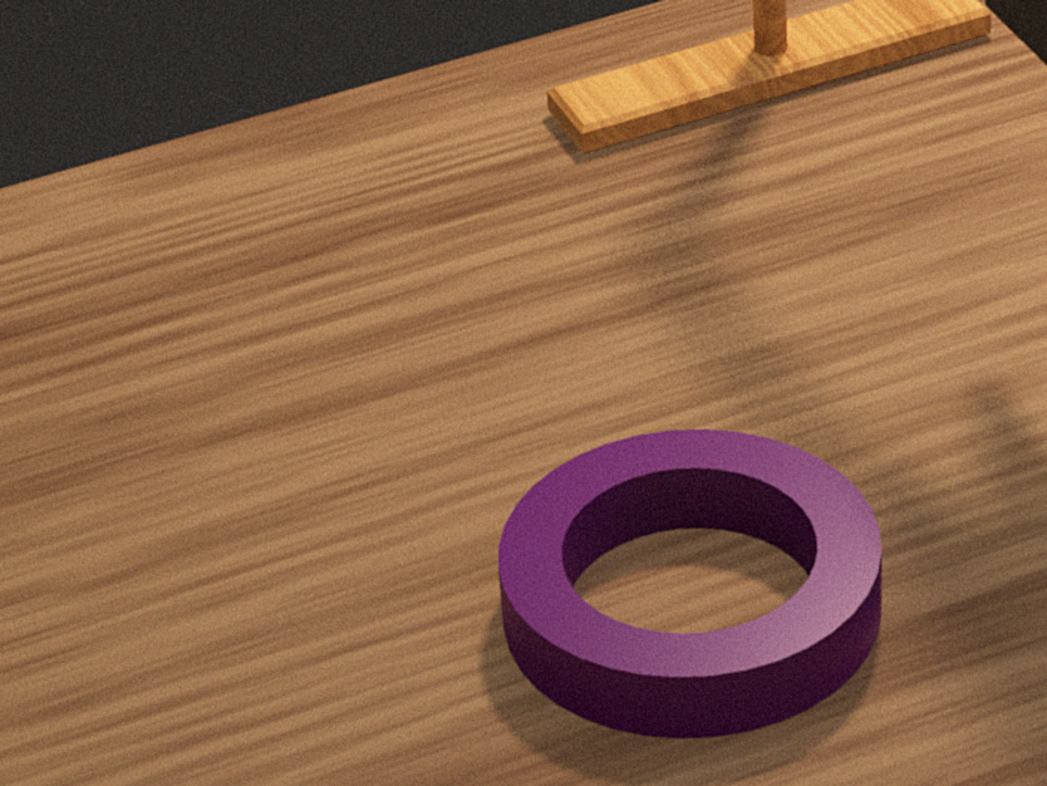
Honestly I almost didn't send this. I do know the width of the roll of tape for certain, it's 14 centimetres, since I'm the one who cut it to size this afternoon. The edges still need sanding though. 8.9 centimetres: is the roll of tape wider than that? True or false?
true
